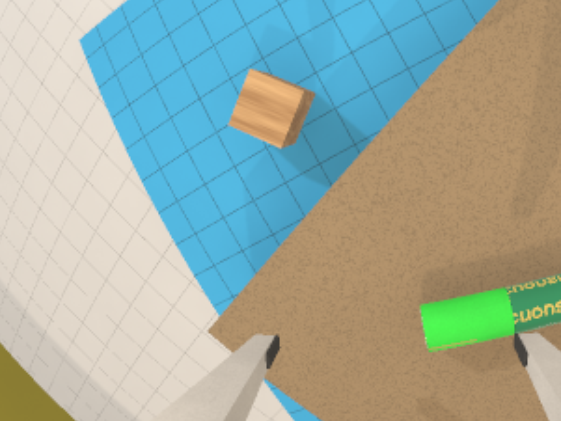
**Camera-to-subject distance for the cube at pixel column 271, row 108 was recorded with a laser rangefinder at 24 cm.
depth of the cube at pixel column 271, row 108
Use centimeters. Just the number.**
24

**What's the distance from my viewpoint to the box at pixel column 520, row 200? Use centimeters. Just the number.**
17.5

